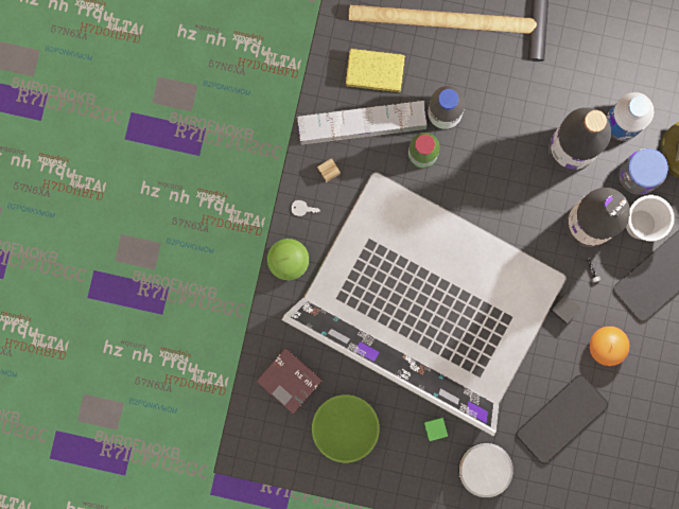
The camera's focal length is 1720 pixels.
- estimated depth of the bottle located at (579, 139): 2.55 meters
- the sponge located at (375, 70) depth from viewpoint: 2.76 meters
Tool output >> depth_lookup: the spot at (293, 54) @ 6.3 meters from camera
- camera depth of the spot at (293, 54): 6.3 meters
